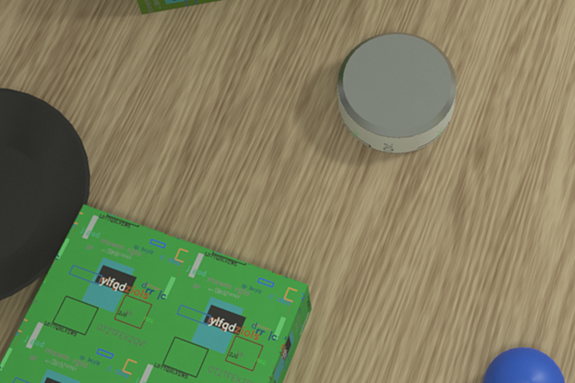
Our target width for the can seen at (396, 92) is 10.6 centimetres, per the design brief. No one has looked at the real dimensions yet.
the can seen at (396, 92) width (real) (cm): 8.3
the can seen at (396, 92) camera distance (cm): 72.8
